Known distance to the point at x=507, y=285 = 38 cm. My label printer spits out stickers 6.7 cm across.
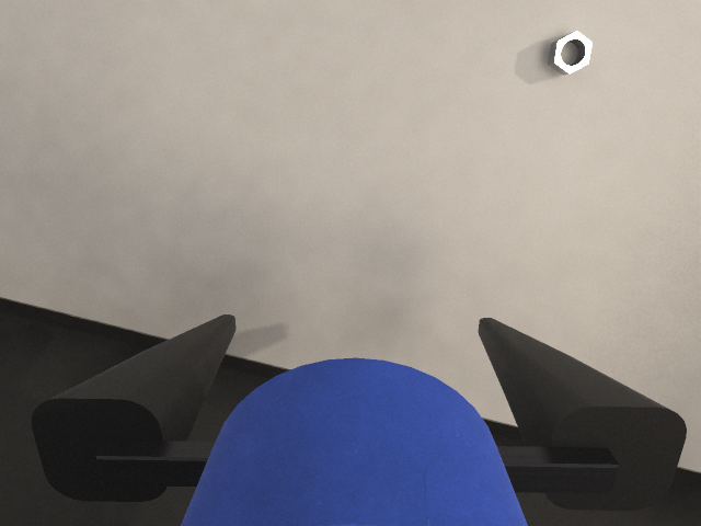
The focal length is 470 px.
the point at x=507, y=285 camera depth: 38 cm.
